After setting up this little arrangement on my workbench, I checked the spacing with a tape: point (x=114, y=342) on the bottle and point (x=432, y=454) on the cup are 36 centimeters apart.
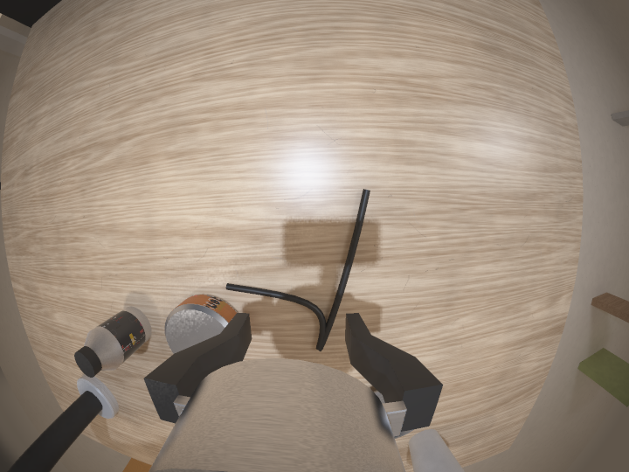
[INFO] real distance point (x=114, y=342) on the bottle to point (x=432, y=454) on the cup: 36 centimeters.
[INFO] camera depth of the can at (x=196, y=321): 19.6 centimeters.
